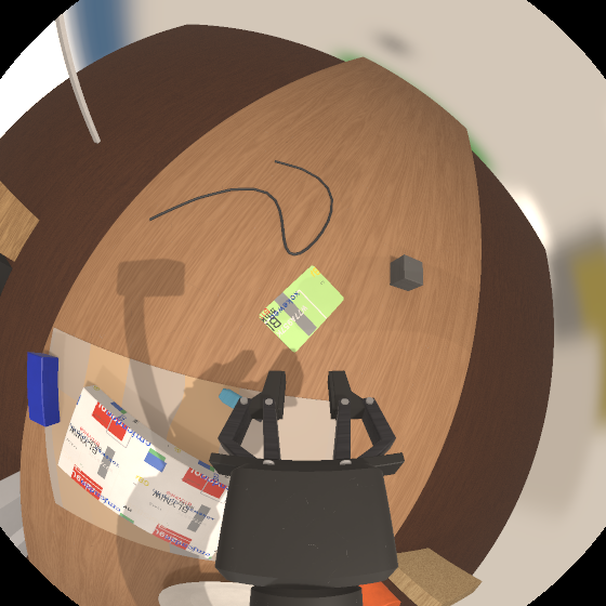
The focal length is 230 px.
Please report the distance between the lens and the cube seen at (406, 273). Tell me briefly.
In camera coordinates, the cube seen at (406, 273) has a depth of 26.4 centimetres.
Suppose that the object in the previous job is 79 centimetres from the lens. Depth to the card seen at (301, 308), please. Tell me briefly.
The distance between the lens and the card seen at (301, 308) is 25 centimetres.
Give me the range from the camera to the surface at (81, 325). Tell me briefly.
Along the camera's viewing axis, the surface at (81, 325) is 17.4 centimetres out.
